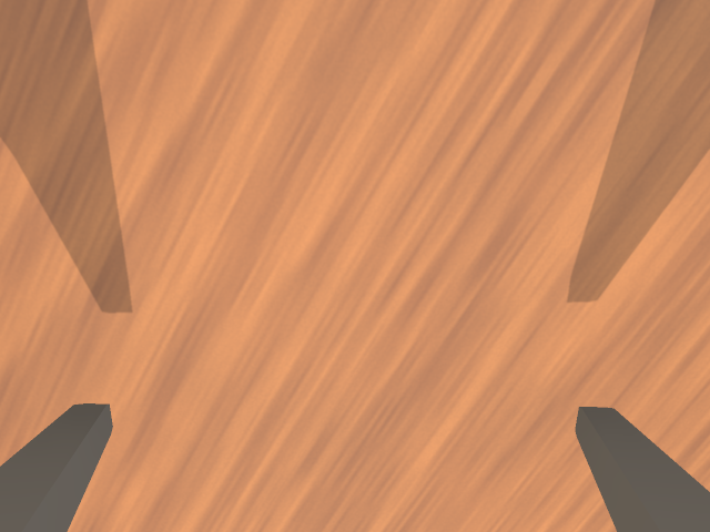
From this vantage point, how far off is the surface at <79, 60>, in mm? About 126 mm
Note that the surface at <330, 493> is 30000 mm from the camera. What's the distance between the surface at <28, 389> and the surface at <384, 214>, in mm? About 90 mm
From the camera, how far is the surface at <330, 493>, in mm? It looks closer to 167 mm, so I'd double-check that 30000 mm.
